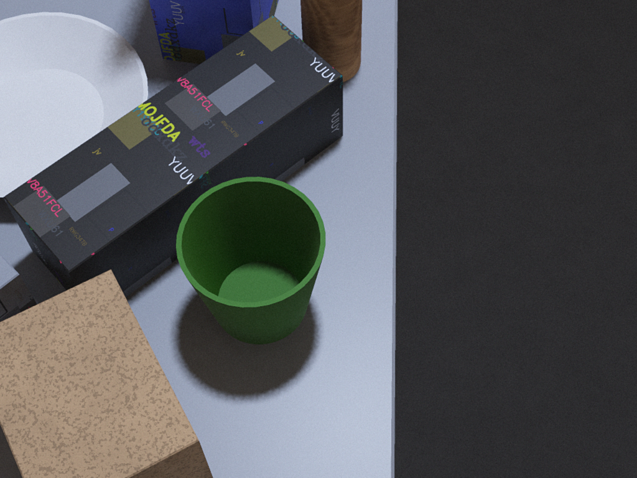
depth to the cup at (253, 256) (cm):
63.9
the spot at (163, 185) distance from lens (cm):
60
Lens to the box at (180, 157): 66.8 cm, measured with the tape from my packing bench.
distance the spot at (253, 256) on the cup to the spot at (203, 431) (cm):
12.5
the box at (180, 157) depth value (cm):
66.8
